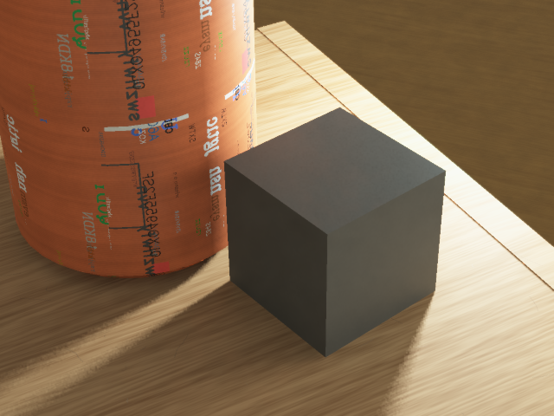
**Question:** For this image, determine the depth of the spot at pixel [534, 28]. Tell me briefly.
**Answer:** 365.4 centimeters, roughly.

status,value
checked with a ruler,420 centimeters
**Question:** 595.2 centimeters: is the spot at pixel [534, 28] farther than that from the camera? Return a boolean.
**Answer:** false

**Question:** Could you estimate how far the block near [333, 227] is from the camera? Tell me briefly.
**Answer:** Depth: 39.3 centimeters.

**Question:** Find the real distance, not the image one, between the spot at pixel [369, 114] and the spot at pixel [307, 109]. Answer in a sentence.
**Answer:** It comes to 3 centimeters.

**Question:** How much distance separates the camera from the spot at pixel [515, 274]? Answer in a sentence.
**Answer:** It's 46 centimeters away.

